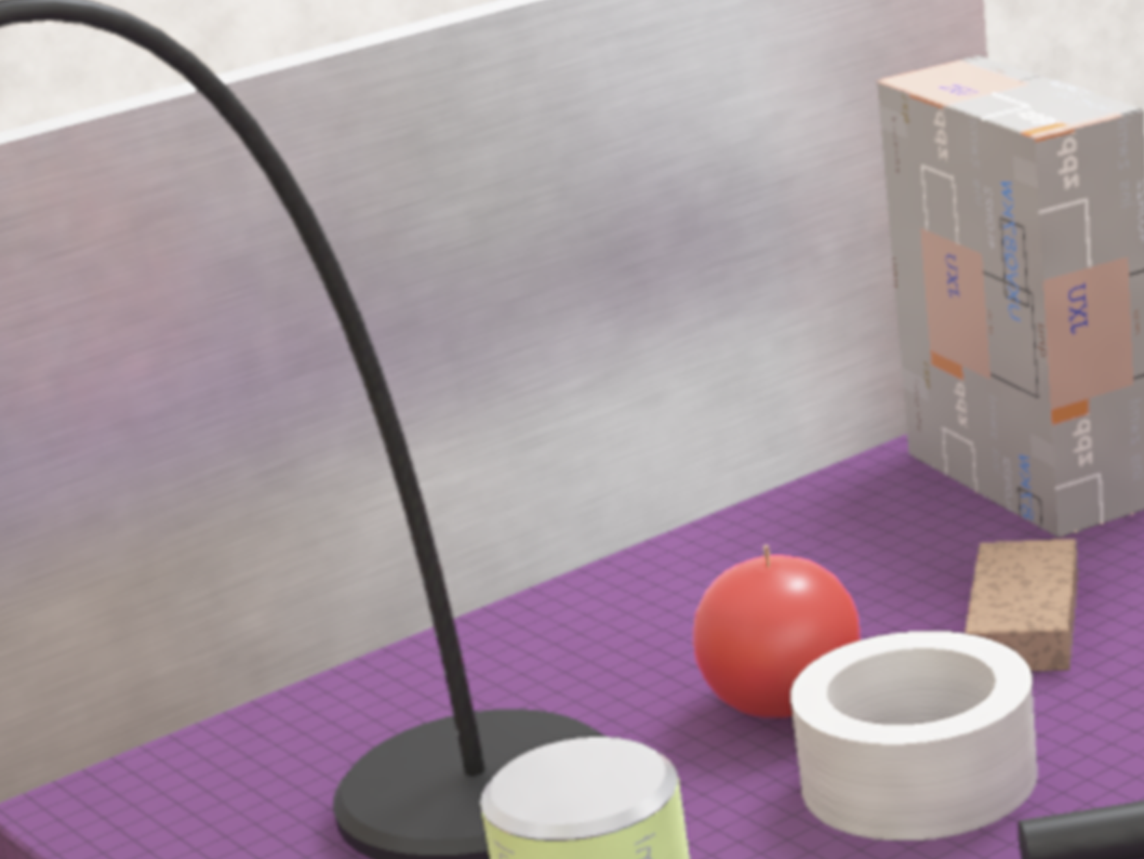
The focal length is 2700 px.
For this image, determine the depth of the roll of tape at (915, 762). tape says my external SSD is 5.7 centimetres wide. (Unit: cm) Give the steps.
Real size ≈ 10.2 cm
Endpoints: (799, 747), (1033, 724)
Size in the image = √((1033 - 799)² + (747 - 724)²) = 235 px
Depth = focal length · real size / size in the image = 2700 · 10.2 / 235 = 117.2 cm
